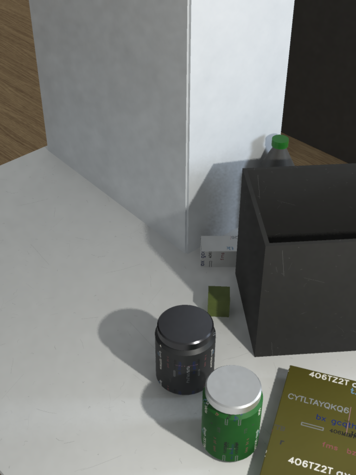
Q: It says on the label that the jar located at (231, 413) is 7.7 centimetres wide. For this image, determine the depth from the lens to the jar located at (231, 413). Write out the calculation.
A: Actual size = 7.7 cm (as stated)
Edges: (202, 411), (261, 415)
Size in pixels = √((261 − 202)² + (415 − 411)²) = 59 px
Focal length ≈ 700 px
Depth = focal length × actual size ÷ size in pixels = 700 × 7.7 ÷ 59 = 91.4 cm
